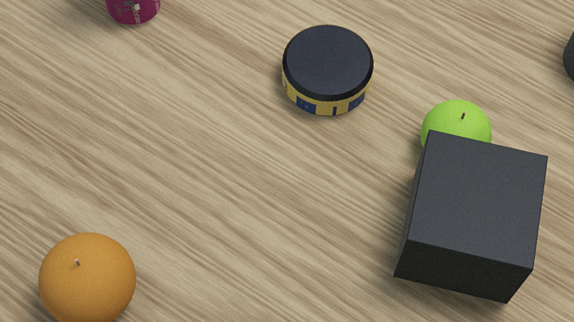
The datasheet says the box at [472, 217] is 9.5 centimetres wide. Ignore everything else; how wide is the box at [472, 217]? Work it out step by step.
True size = 9.5 cm (from the question)
There's nothing to calculate: the width is 9.5 cm.
